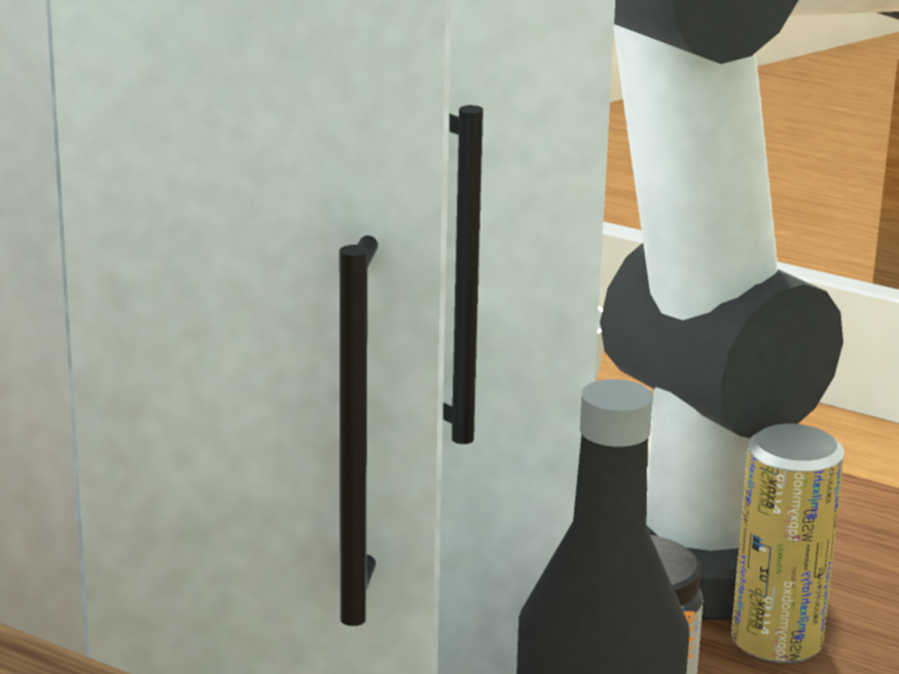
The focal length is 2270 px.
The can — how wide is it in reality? 5.3 cm
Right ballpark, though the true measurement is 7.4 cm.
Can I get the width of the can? 7.4 cm
